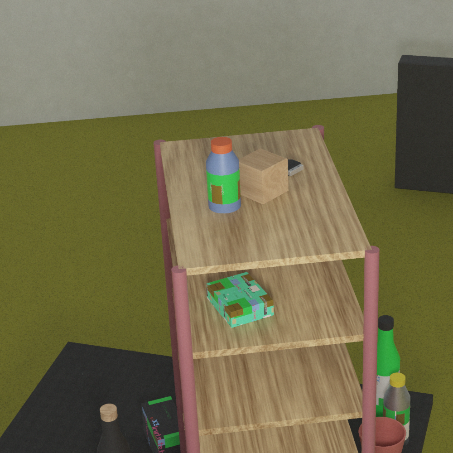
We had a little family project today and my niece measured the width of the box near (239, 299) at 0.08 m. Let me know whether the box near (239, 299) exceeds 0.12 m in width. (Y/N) N
